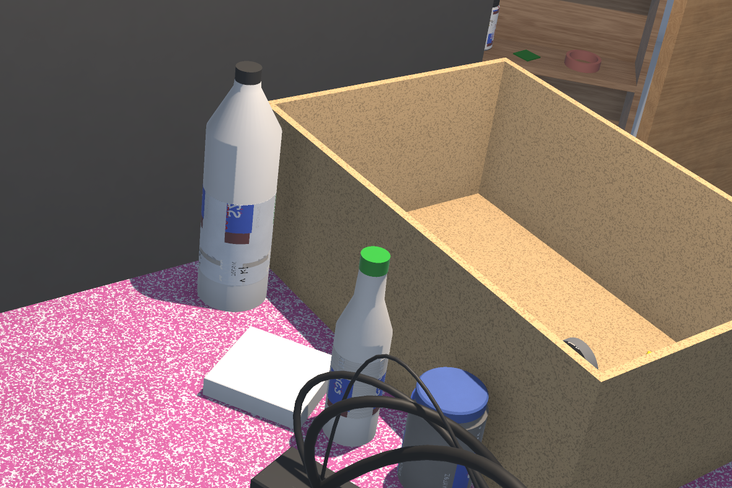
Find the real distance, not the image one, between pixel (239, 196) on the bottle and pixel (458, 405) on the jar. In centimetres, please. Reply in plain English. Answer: ~38 centimeters
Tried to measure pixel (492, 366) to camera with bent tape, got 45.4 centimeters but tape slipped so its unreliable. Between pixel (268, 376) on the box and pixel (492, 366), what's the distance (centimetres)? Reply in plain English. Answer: Close to 26.9 centimeters.
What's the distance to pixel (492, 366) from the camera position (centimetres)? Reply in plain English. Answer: Looks like 118.4 centimeters.
